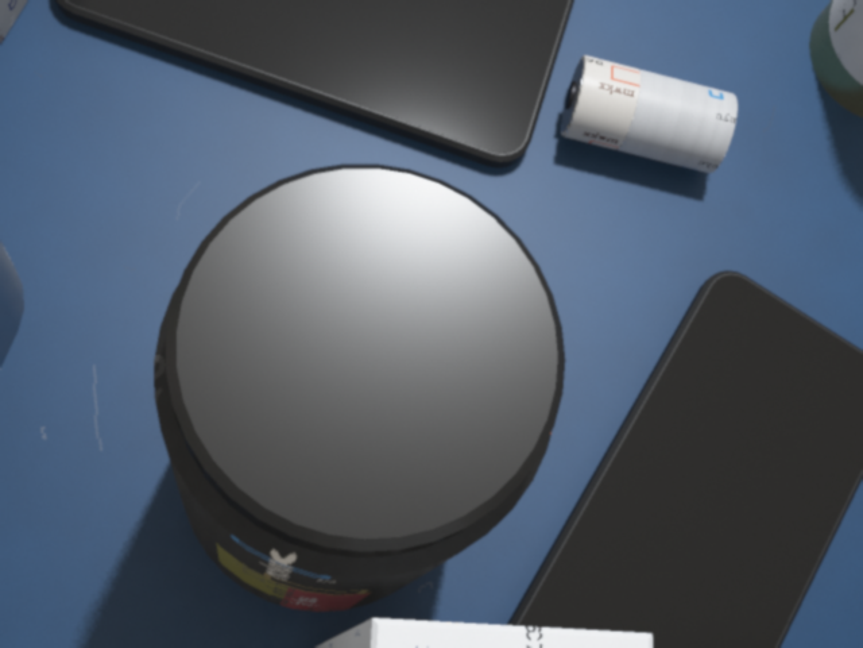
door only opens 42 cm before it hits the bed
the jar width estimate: 8.2 cm
